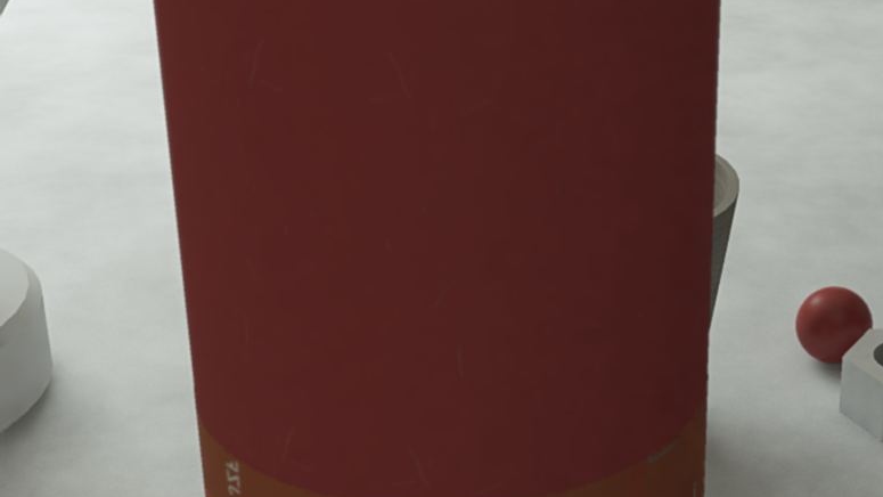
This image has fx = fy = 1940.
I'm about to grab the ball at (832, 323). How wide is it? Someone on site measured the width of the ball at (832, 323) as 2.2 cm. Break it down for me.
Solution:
Physical span = 2.2 cm (from the question)
No estimate is needed, so the answer is 2.2 cm.
